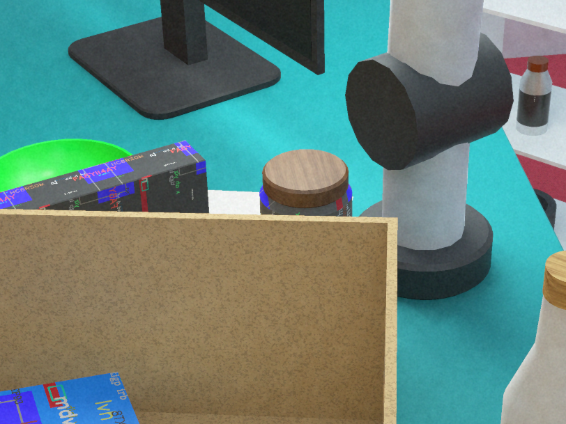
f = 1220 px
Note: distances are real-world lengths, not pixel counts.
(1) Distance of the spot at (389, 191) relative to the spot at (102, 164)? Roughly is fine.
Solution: Just about 24 cm.
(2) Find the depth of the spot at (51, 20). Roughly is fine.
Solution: Around 148 cm.
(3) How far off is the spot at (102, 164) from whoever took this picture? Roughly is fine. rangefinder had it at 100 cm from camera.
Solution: I'll go with the given 100 cm.
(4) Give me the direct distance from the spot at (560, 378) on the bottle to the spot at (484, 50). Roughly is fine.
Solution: Straight line: 36 cm.
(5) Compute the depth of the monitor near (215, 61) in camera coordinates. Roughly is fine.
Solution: 135 cm from the camera.
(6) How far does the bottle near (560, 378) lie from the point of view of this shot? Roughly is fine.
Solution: The depth is 64 cm.
